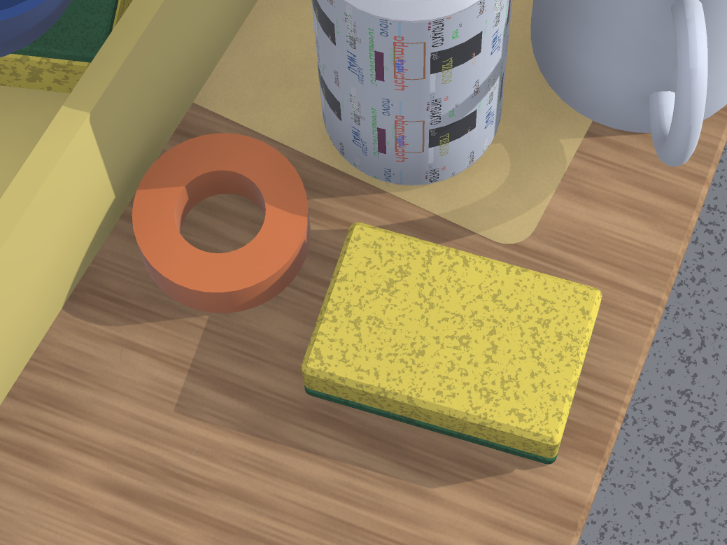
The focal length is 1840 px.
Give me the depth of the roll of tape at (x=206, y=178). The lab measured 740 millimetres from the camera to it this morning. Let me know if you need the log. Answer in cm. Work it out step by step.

Depth ≈ 74.0 cm (given)
So the depth is 74.0 cm.
